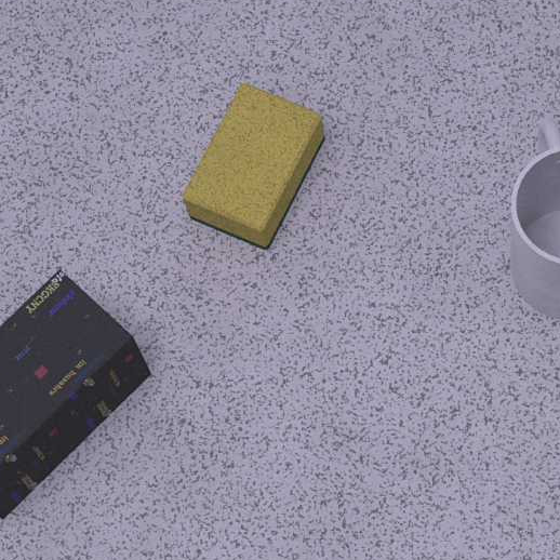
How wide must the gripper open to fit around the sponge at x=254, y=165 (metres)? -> about 0.06 metres
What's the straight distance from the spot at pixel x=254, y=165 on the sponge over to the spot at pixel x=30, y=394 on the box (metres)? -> about 0.21 metres
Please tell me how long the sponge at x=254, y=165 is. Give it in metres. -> about 0.09 metres
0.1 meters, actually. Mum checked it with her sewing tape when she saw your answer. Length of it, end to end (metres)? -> 0.1 metres
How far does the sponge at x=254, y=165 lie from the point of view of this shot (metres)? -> about 1.47 metres
